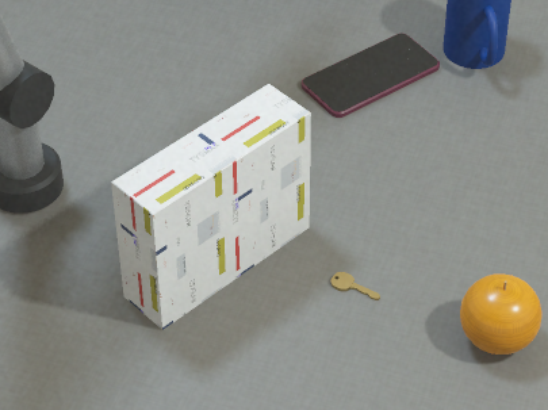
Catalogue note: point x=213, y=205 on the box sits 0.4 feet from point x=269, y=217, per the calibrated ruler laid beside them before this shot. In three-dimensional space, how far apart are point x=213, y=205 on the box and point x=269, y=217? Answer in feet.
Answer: 0.4 feet
